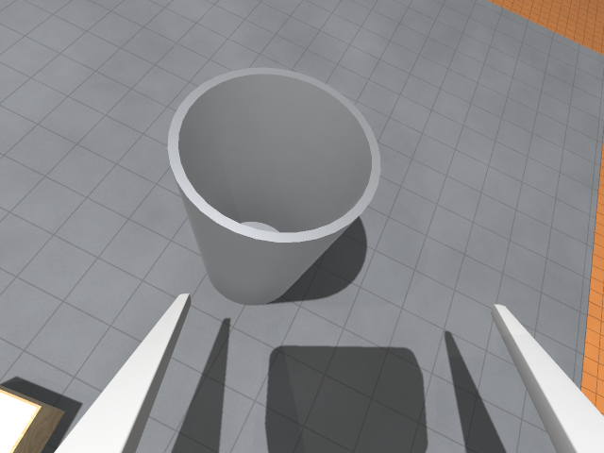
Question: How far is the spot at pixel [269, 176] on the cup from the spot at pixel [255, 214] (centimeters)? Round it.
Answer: 3 cm

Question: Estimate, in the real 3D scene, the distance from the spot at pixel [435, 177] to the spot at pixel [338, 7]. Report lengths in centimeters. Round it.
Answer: 16 cm

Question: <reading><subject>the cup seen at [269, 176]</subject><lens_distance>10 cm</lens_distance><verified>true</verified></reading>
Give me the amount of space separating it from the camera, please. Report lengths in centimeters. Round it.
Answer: 10 cm

